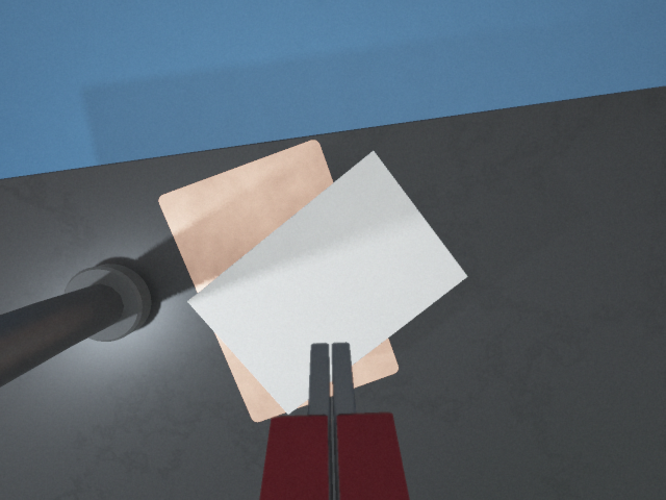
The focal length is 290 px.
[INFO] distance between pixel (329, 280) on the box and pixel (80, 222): 31.1 centimeters
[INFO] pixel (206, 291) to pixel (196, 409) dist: 21.1 centimeters
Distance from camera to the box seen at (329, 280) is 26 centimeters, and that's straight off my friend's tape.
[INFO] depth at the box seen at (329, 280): 26 centimeters
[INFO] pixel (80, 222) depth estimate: 33.8 centimeters
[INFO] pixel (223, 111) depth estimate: 89.7 centimeters
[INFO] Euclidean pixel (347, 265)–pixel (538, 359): 30.9 centimeters
